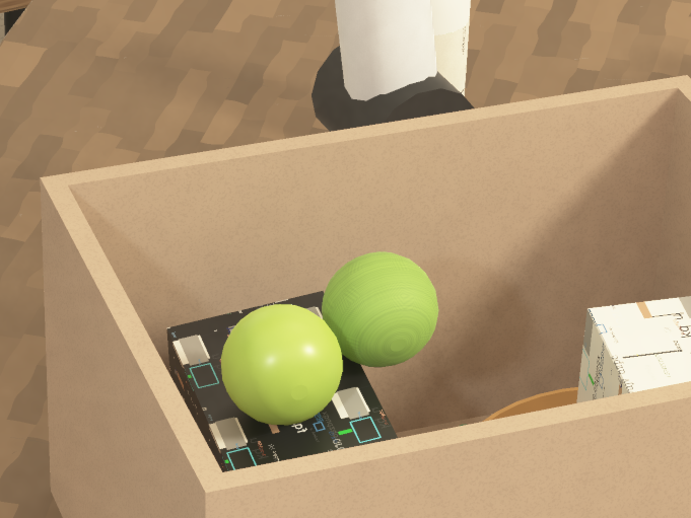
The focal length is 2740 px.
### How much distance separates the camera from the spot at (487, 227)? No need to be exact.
roughly 5 feet

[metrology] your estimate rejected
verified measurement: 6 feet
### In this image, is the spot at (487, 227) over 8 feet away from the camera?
no

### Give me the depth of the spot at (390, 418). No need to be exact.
roughly 6 feet

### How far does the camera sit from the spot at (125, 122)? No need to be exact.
roughly 7 feet

